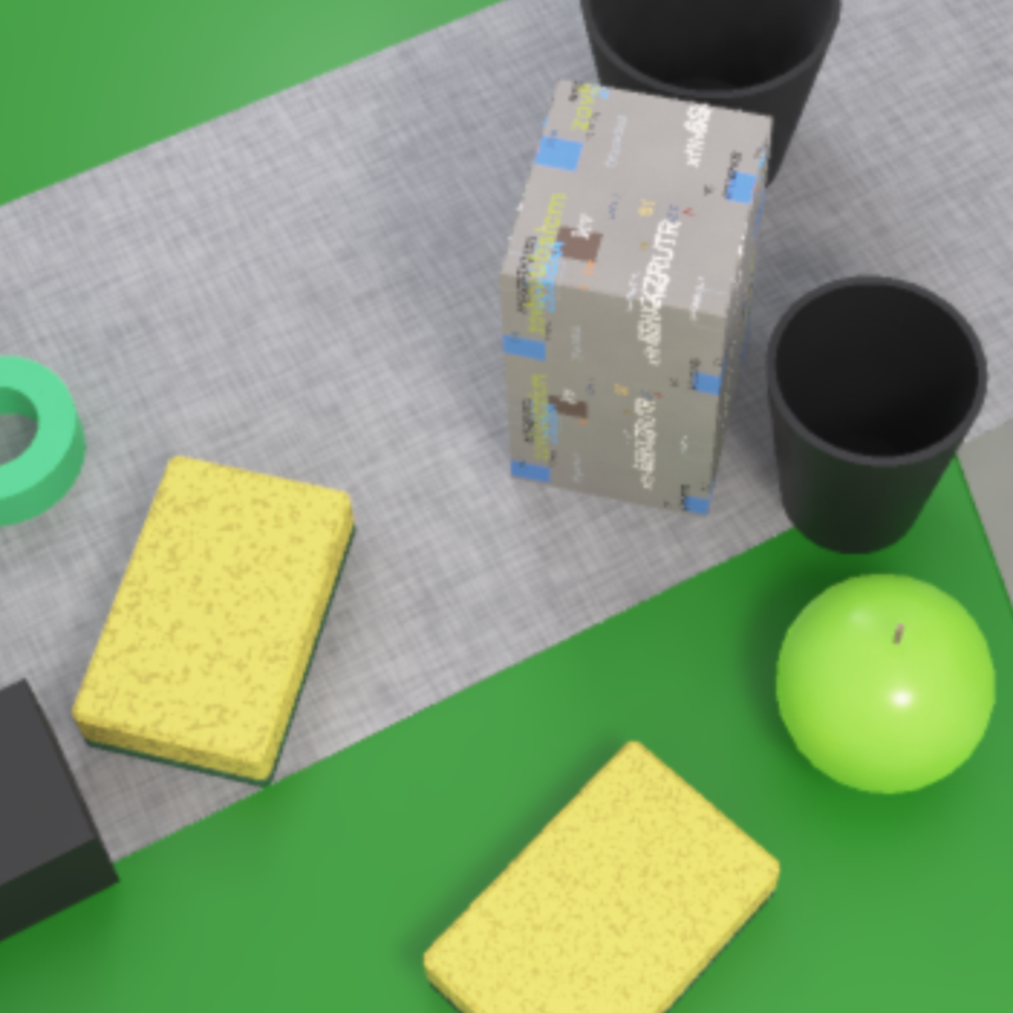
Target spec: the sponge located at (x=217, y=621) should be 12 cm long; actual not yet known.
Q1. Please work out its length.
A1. 9.9 cm

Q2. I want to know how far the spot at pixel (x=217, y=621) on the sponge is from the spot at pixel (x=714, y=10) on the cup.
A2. 29.2 cm

